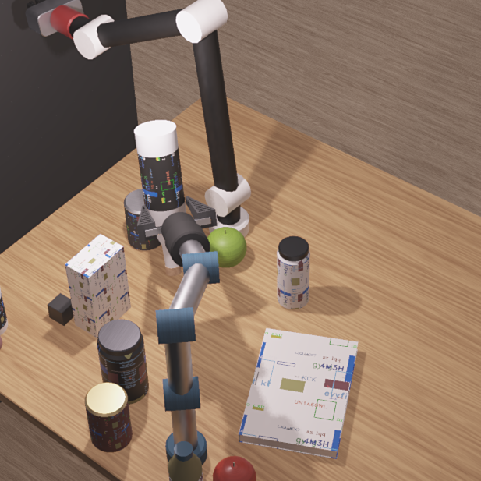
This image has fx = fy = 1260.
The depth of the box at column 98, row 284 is 2.31 meters.
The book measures 0.17 meters across.
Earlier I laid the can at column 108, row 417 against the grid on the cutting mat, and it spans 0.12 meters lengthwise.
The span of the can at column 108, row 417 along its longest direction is 0.12 meters.
